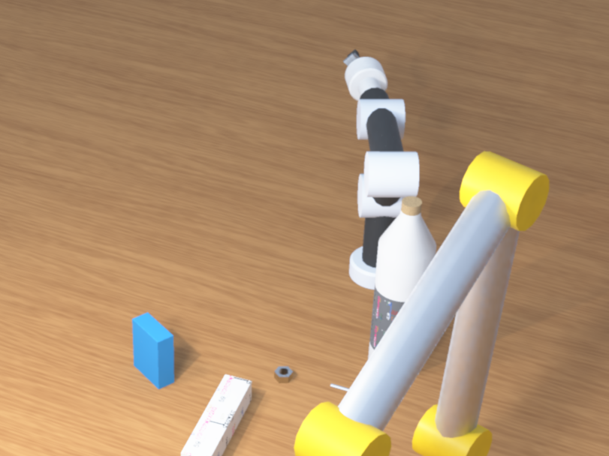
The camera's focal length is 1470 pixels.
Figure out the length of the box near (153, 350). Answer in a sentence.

The longest visible dimension of the box near (153, 350) is 0.4 ft.

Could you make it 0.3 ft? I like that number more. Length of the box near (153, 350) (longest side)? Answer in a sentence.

The longest visible dimension of the box near (153, 350) is 0.4 ft.

